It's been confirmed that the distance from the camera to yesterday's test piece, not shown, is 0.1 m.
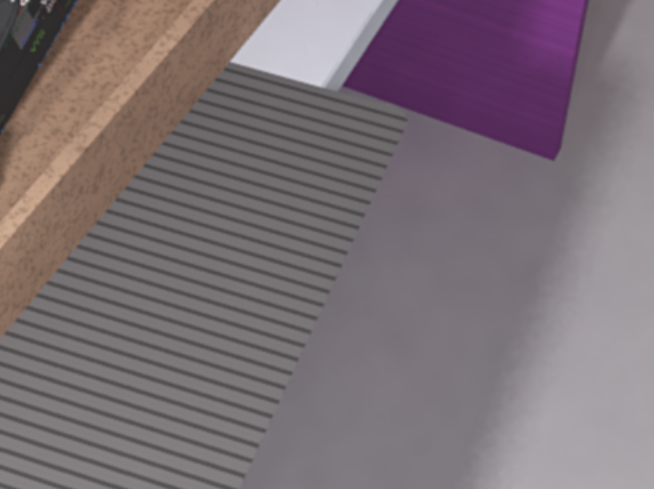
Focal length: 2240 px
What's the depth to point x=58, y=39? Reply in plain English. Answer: Roughly 1.5 m from the viewpoint.
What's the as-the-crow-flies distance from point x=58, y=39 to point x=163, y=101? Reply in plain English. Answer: About 0.12 m, straight-line.
